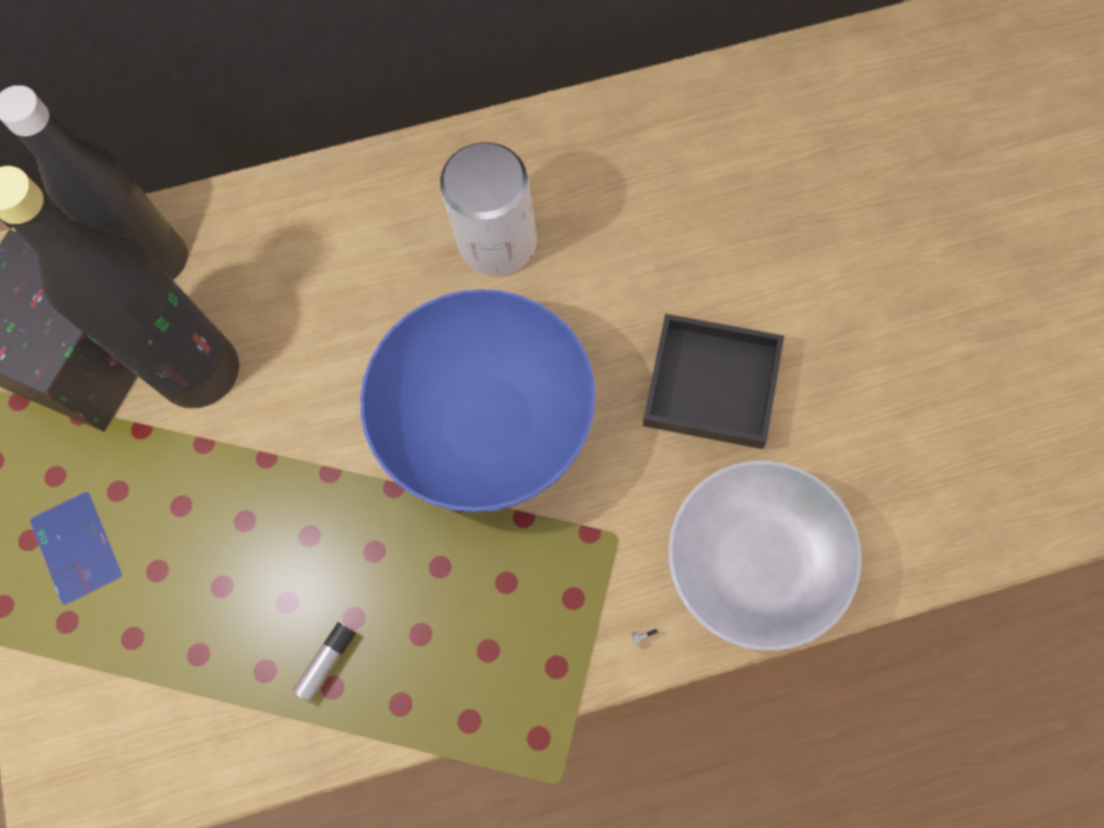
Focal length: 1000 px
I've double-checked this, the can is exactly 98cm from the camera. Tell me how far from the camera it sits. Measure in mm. The depth is 980 mm.
